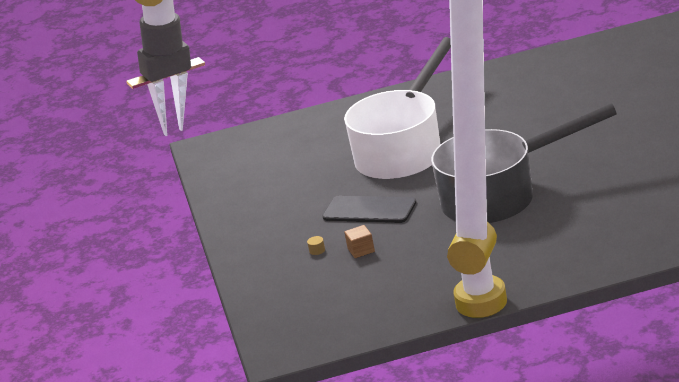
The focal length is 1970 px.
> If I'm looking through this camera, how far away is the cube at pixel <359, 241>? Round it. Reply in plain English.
Measured from the camera, the cube at pixel <359, 241> is 340 centimetres away.
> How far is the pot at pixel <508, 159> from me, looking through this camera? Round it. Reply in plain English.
The depth of the pot at pixel <508, 159> is 354 centimetres.
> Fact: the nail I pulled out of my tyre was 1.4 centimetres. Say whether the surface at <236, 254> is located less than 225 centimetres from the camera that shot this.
Nope
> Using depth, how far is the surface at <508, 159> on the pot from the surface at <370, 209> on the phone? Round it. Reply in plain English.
A string stretched from the surface at <508, 159> on the pot to the surface at <370, 209> on the phone would measure 26 centimetres.
